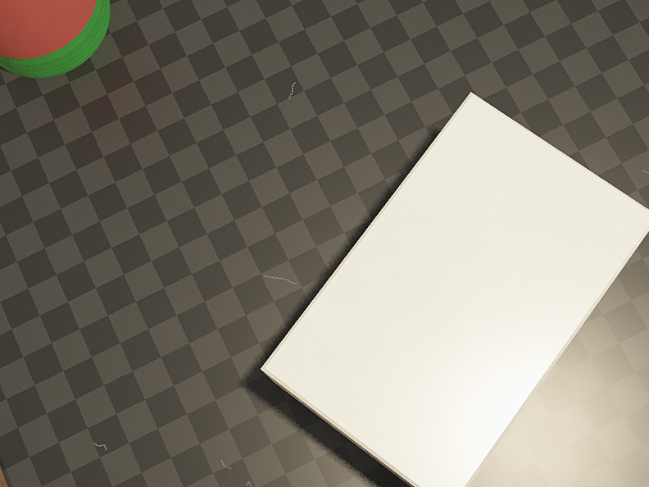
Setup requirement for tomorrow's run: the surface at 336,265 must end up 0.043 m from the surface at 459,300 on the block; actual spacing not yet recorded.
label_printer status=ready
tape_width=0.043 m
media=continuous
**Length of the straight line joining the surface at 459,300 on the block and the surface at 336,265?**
0.054 m.

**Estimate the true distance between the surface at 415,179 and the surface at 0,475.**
0.862 m.

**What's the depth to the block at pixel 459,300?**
0.248 m.

